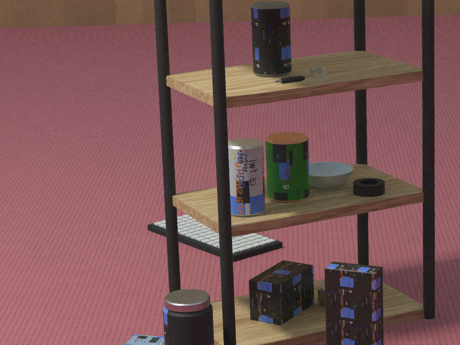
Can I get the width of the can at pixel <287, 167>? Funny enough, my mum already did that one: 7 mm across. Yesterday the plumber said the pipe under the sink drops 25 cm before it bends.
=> It looks closer to 7 cm, so I'd double-check that 7 mm.
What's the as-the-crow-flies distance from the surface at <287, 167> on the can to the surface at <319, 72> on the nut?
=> 17 cm
